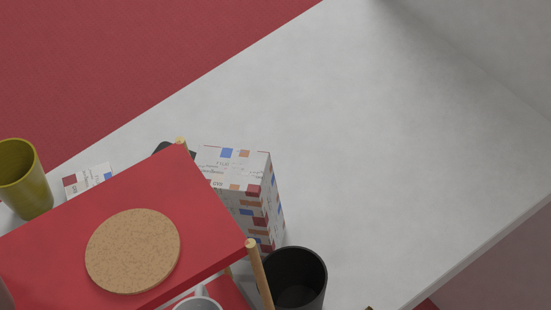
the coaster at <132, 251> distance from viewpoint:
82 centimetres
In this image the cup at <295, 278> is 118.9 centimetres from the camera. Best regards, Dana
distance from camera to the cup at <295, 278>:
118.9 centimetres
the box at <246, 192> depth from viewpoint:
107.7 centimetres
